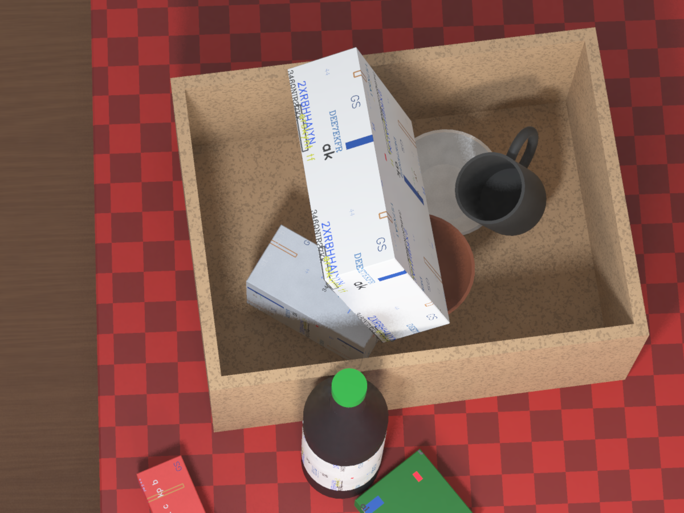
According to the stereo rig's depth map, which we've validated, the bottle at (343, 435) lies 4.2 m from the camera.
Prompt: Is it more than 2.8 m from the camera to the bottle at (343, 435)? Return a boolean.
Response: true

